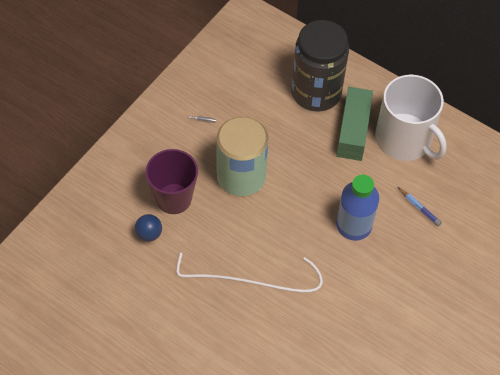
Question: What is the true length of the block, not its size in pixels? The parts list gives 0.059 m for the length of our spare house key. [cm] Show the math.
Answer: Distance from the camera ≈ 163.7 cm
Endpoints: (349, 159), (360, 89)
Span in the image = √((360 − 349)² + (159 − 89)²) = 71 px
Focal length ≈ 1070 px
True span = distance from the camera × span in the image ÷ focal length = 163.7 × 71 ÷ 1070 = 10.9 cm
